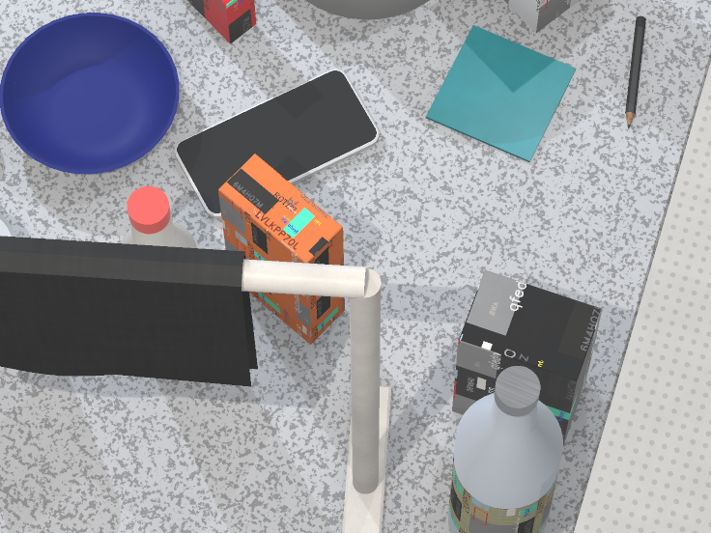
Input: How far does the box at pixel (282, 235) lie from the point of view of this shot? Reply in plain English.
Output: Close to 1.94 m.
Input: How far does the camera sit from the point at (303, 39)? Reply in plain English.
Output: Somewhere near 2.19 m.
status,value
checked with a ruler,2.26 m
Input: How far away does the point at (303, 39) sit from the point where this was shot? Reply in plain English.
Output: Depth: 2.26 m.
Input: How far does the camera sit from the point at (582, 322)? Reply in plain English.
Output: It's 1.99 m away.
